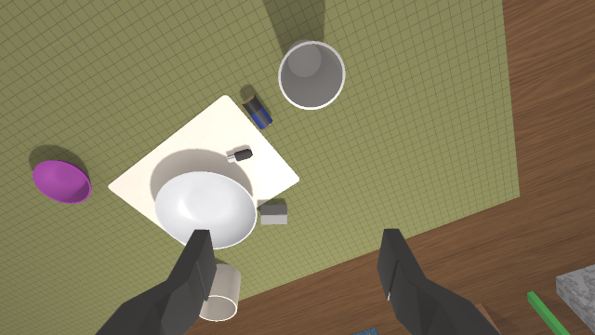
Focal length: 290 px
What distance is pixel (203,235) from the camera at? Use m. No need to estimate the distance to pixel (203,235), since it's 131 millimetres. 0.131
